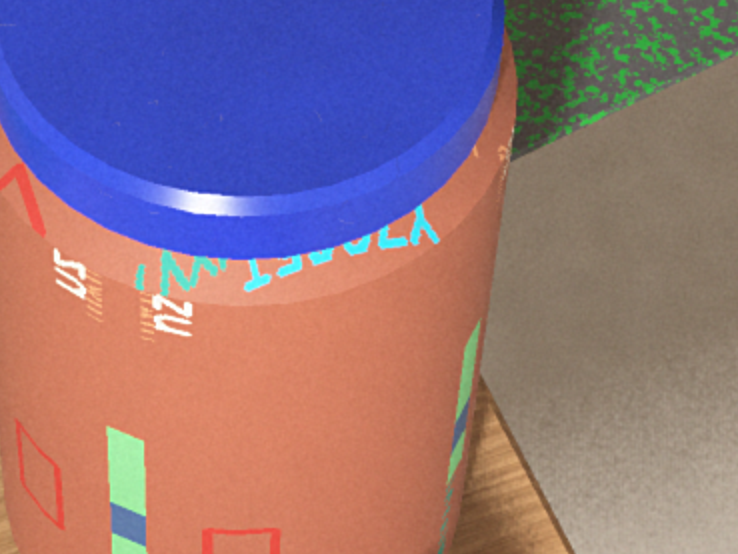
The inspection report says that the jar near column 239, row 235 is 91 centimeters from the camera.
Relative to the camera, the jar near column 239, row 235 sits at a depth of 91 centimeters.
